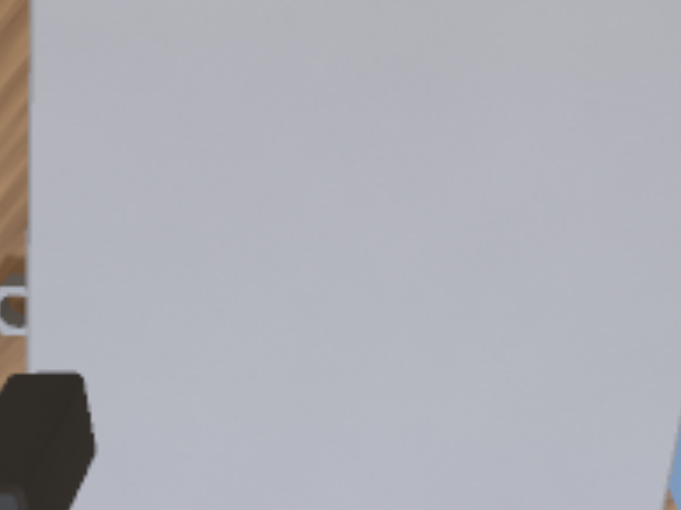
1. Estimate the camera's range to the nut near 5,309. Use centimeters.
~29 cm
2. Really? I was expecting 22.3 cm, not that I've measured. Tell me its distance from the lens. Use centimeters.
~29 cm
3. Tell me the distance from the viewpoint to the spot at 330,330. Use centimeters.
~18.2 cm
